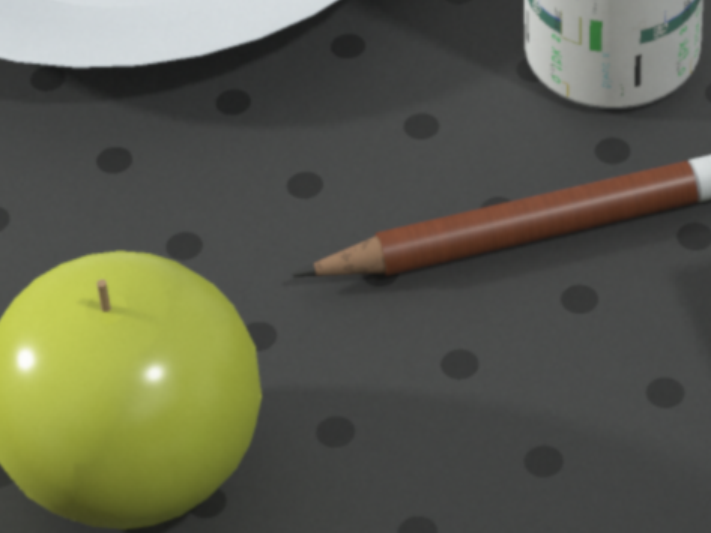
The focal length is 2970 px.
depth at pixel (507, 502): 0.796 m
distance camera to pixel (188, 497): 0.77 m
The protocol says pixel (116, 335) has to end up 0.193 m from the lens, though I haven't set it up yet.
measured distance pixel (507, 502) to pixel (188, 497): 0.088 m
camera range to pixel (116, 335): 0.755 m
